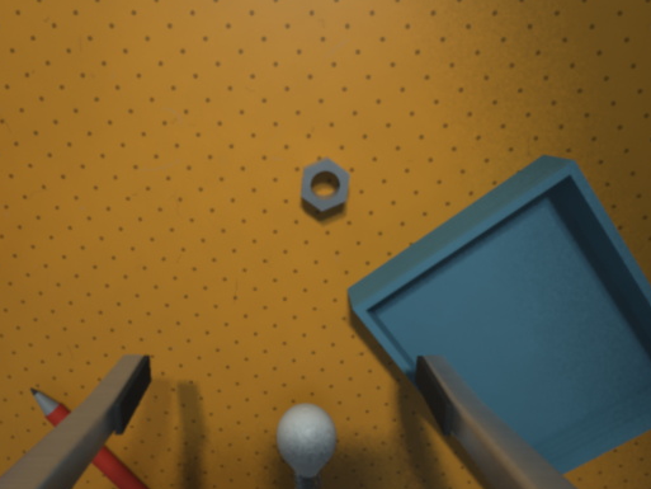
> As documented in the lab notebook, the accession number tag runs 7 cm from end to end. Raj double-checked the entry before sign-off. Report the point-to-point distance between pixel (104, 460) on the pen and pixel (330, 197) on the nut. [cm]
approx. 18.2 cm
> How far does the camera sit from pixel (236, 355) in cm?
approx. 20.6 cm
